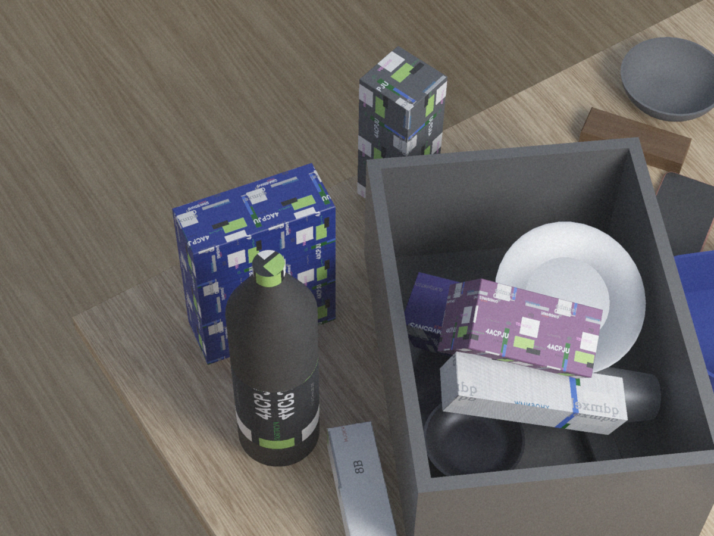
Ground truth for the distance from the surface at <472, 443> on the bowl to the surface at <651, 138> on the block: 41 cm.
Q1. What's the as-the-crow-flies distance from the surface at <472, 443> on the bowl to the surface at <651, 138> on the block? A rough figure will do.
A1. 41 cm.

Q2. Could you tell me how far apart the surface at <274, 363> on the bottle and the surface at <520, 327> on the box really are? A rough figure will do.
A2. 21 cm.

